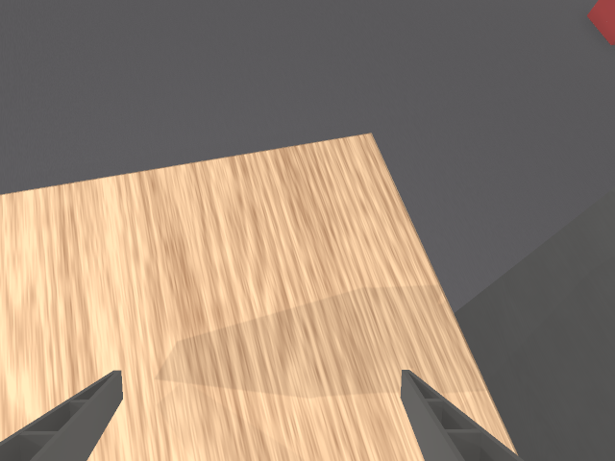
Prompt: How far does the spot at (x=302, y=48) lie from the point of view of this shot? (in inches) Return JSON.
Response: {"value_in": 54.9}

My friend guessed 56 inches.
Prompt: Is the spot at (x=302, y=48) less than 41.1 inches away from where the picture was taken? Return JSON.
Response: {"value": false}

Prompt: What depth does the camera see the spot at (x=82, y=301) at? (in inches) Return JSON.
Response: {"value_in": 7.7}

